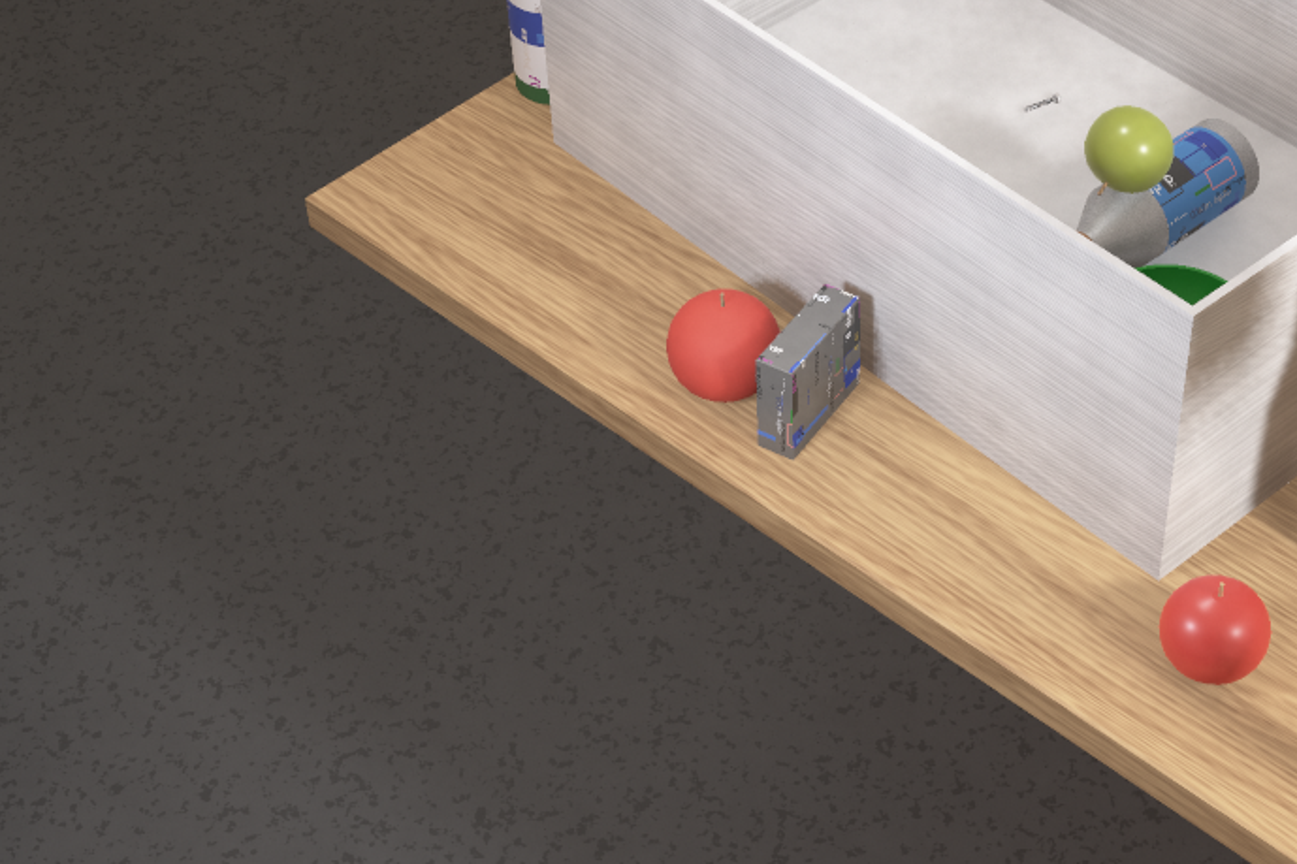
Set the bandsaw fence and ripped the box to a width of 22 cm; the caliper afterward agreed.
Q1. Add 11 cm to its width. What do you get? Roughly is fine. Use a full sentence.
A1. It works out to 33 cm.

